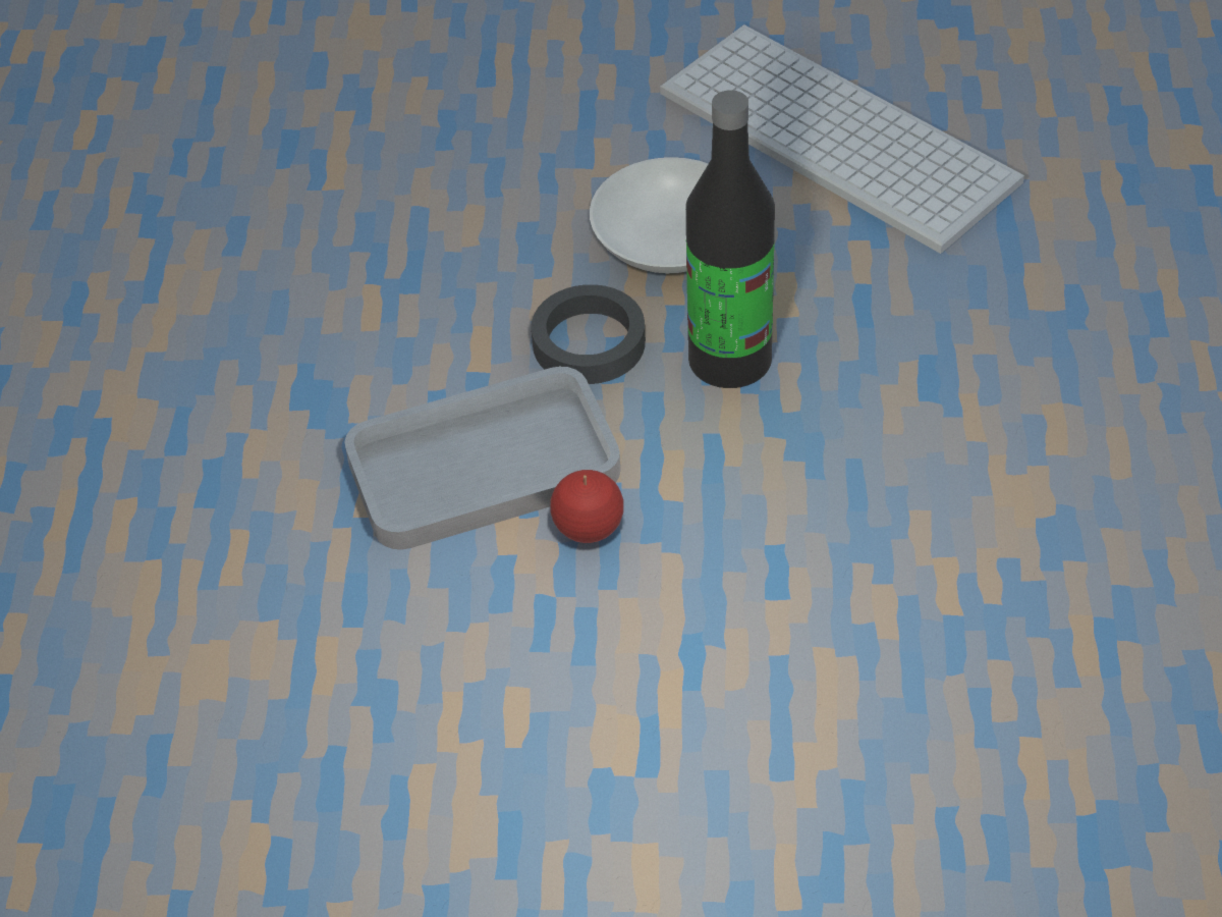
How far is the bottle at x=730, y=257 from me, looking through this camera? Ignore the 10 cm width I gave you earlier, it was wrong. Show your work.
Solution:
Real size ≈ 7.3 cm
Endpoints: (686, 238), (773, 238)
Size in pixels = 773 - 686 = 87 px
Focal length ≈ 2280 px
Distance = focal length · real size / size in pixels = 2280 · 7.3 / 87 = 191.3 cm
